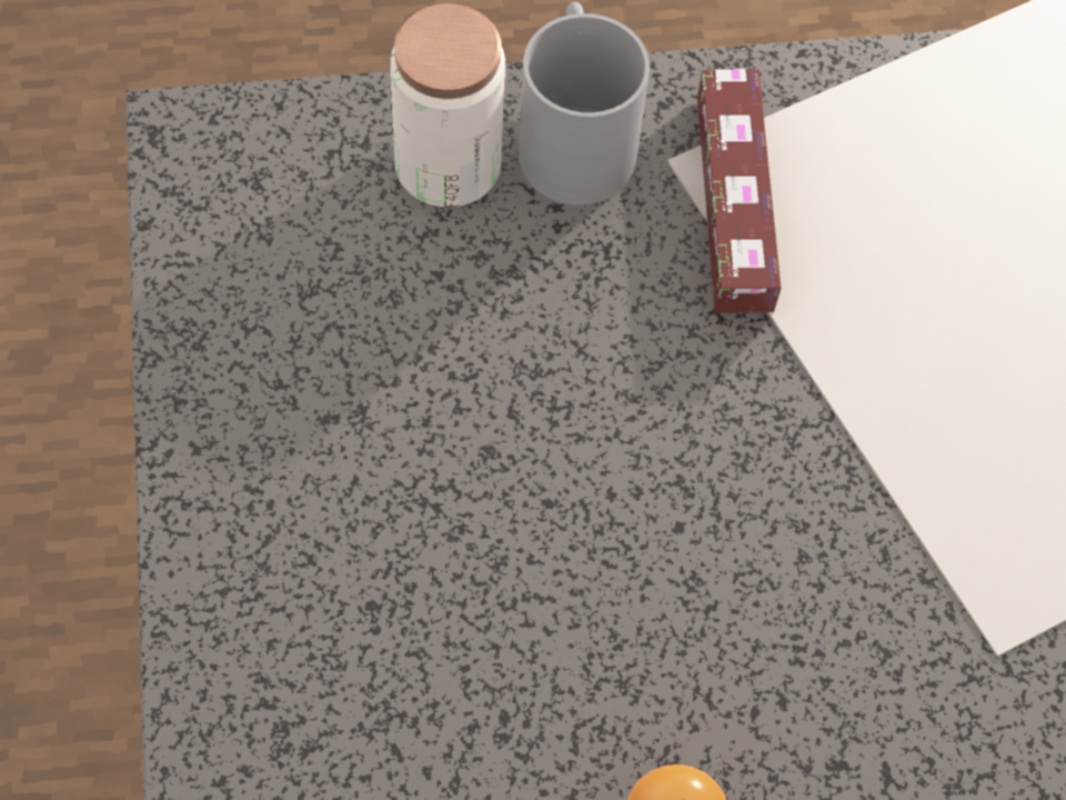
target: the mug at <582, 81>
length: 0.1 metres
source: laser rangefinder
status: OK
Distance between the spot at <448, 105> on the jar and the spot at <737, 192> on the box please 0.17 metres
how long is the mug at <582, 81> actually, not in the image 0.1 metres
